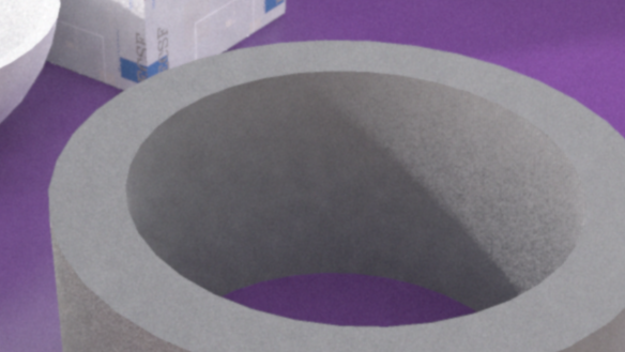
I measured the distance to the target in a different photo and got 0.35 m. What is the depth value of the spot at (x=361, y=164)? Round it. 0.27 m.
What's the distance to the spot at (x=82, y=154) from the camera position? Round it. 0.23 m.
